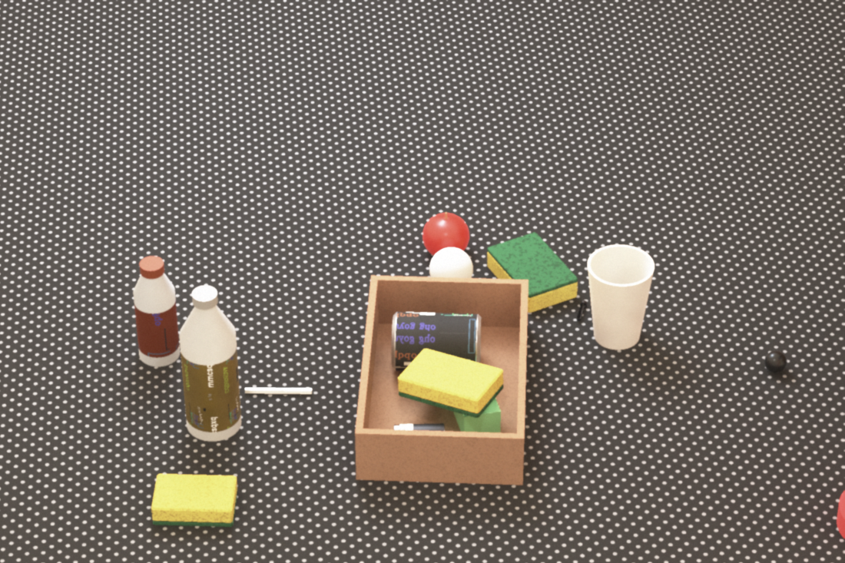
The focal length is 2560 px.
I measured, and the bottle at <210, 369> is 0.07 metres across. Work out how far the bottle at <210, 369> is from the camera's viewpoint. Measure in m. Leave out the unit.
3.27

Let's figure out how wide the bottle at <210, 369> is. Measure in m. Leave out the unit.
0.07

